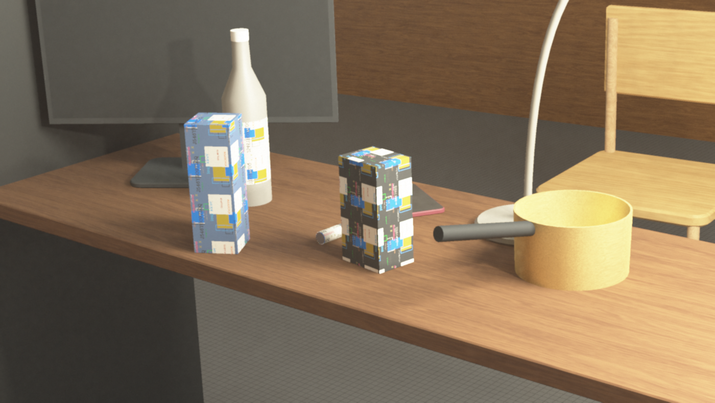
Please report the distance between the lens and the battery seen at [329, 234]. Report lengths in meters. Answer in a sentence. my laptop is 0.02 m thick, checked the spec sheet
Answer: It's about 1.99 m away.
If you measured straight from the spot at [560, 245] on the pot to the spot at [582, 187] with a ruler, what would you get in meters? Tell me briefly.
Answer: Close to 1.37 m.
